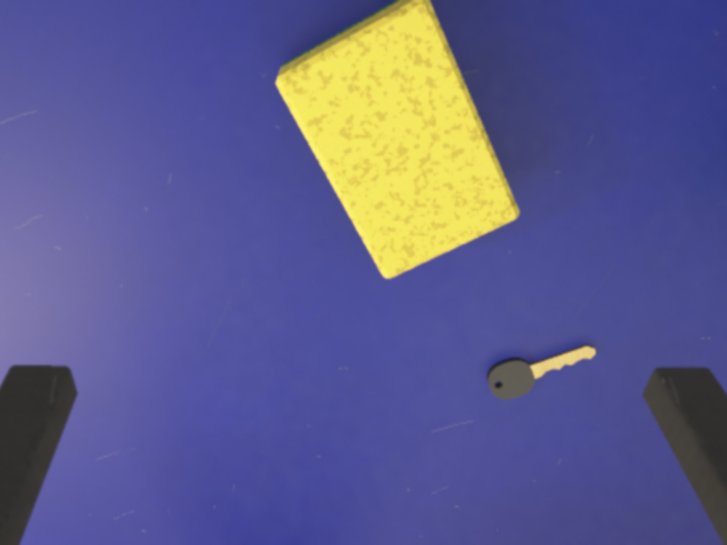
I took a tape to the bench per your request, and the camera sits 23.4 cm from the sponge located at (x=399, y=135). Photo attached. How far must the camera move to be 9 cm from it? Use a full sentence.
That would be 14.4 cm.

